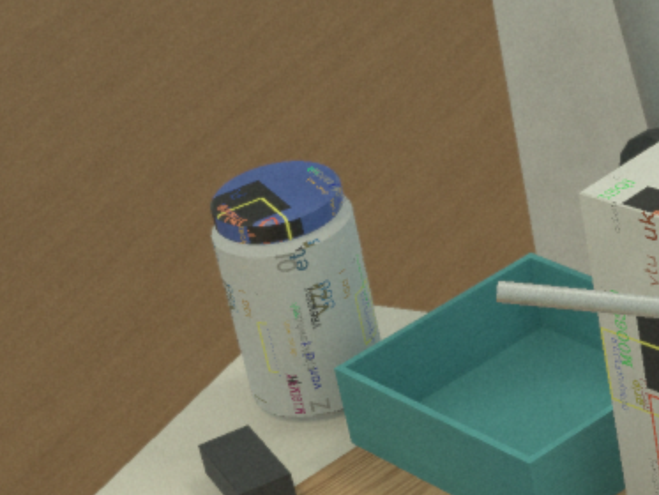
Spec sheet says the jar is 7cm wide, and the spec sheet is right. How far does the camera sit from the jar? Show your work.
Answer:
Physical span ≈ 7.0 cm (as stated)
Edge pixels: (230, 305), (367, 275)
Span in the image = sqrt((367 - 230)^2 + (305 - 275)^2) = 140 px
Focal length ≈ 2330 px
Depth = focal length * physical span / span in the image = 2330 * 7.0 / 140 = 116.5 cm
